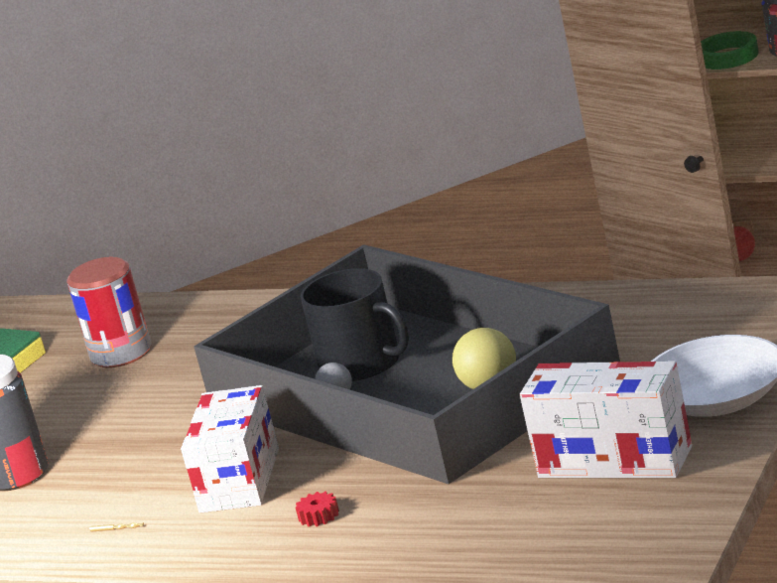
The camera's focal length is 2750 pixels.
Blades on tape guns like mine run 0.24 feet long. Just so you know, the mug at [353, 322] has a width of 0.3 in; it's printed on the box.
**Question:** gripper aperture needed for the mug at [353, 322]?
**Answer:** Roughly 0.3 feet. The 0.3 in figure must have the wrong number or unit.

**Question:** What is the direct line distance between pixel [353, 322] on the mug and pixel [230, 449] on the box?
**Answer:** 0.9 feet.

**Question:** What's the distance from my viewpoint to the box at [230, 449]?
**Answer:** 9.1 feet.

